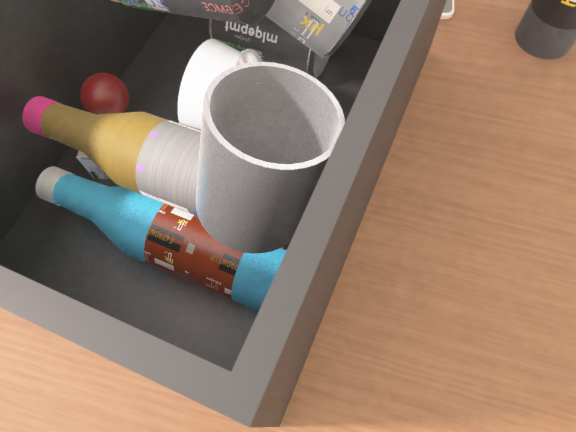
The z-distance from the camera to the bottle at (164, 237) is 13.6 in.
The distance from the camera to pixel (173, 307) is 15 in.
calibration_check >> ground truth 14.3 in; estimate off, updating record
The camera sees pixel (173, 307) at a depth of 14.3 in.
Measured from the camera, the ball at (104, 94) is 14.7 in away.
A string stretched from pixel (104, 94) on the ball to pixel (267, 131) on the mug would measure 7.2 in.
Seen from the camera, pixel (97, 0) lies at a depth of 15.6 in.
